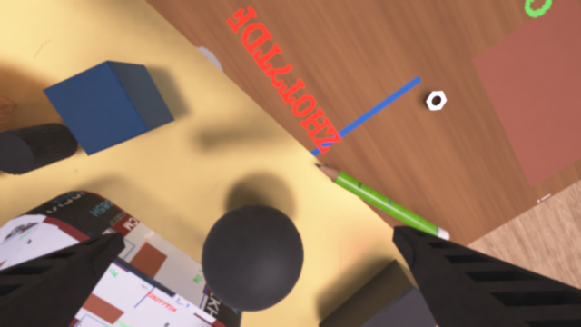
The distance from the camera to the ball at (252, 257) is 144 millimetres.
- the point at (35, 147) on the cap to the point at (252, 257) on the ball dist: 146 millimetres.
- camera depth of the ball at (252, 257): 144 millimetres.
